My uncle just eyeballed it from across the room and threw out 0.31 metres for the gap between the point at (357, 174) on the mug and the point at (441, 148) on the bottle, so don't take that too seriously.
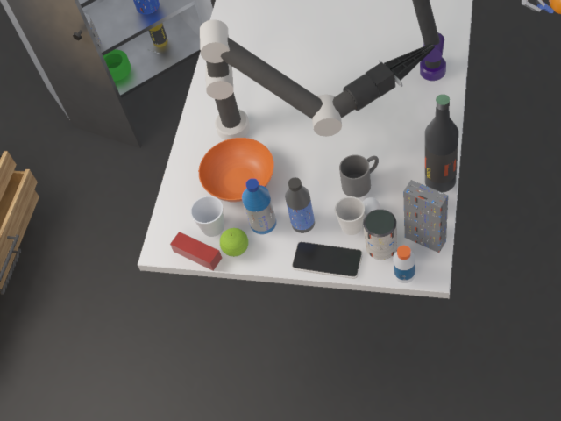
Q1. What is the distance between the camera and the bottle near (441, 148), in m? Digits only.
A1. 1.95

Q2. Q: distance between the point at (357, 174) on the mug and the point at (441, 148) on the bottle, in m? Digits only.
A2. 0.27

